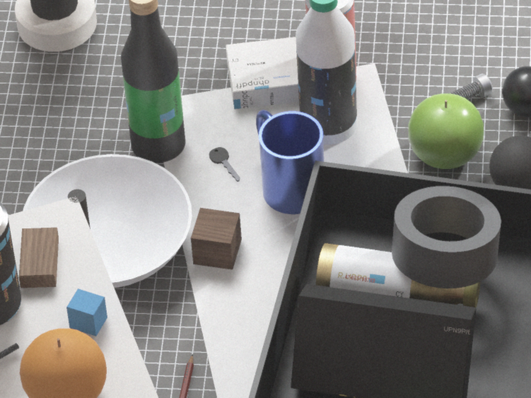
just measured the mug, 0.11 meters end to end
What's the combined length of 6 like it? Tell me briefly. It works out to 0.66 meters.
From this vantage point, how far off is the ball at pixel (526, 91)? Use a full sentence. The ball at pixel (526, 91) is at a depth of 3.24 meters.
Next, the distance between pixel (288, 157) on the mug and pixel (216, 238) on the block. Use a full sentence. The segment joining pixel (288, 157) on the mug and pixel (216, 238) on the block has a length of 0.11 meters.
